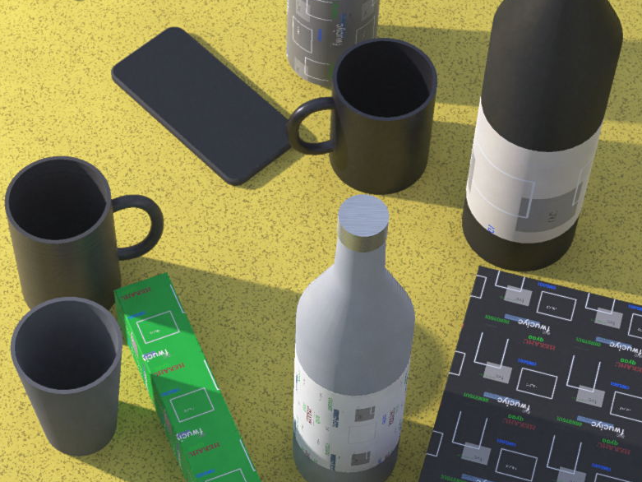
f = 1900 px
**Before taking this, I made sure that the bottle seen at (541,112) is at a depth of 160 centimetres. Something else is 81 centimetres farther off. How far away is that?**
It works out to 241 centimetres.

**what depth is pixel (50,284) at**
The depth is 170 centimetres.

